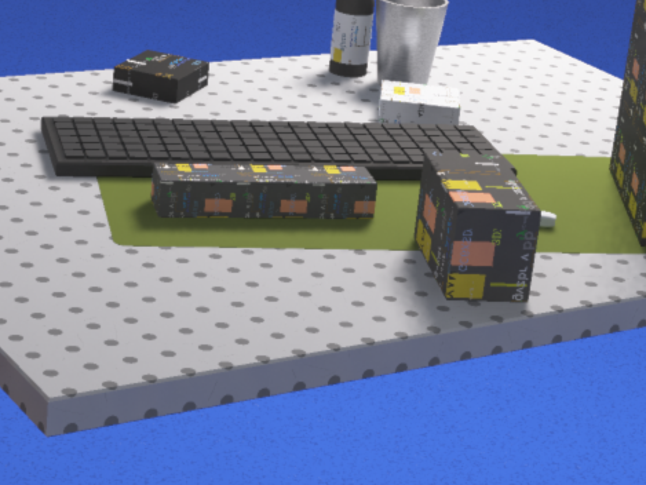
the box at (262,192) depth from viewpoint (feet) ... 5.2
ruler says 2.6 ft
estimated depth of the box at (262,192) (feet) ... 2.6
